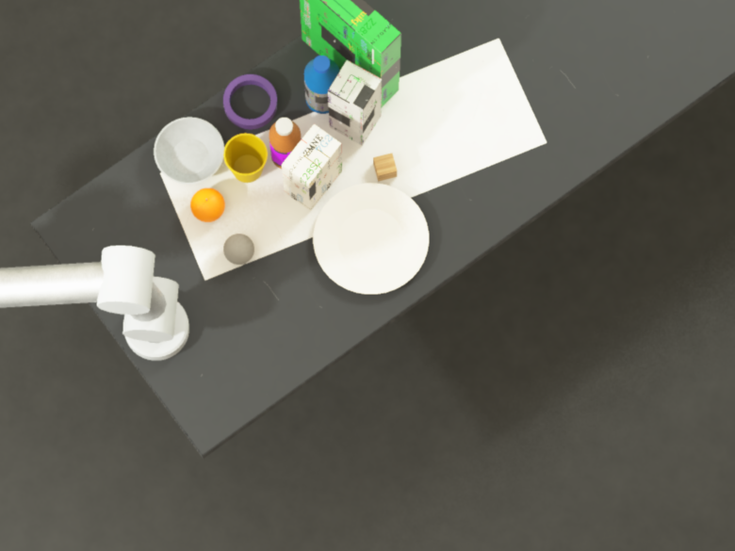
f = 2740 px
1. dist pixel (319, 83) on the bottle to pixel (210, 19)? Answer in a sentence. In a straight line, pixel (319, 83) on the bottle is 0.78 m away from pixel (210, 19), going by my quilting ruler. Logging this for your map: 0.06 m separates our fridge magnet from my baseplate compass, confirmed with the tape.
A straight line from pixel (319, 83) on the bottle to pixel (210, 19) would be 0.78 m long.
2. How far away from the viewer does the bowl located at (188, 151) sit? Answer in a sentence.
The depth of the bowl located at (188, 151) is 4.2 m.
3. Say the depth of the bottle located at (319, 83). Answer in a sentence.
The bottle located at (319, 83) is at a depth of 4.1 m.
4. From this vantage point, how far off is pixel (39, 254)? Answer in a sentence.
The distance between the lens and pixel (39, 254) is 4.72 m.
